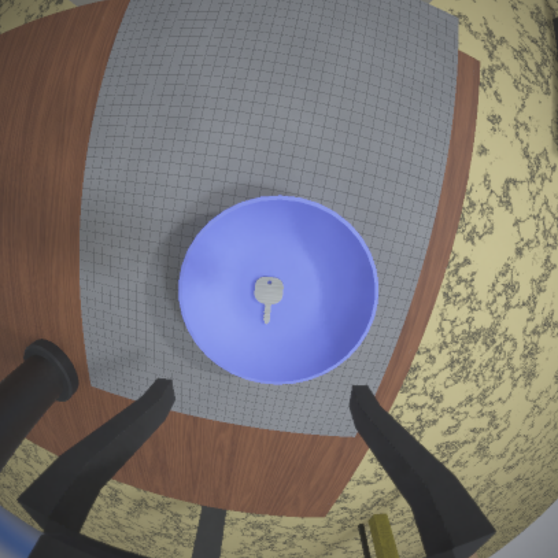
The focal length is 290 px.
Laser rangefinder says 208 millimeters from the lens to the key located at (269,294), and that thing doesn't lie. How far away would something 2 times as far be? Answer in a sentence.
That comes to 416 millimeters.
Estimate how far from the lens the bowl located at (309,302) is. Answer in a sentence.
It's 213 millimeters away.
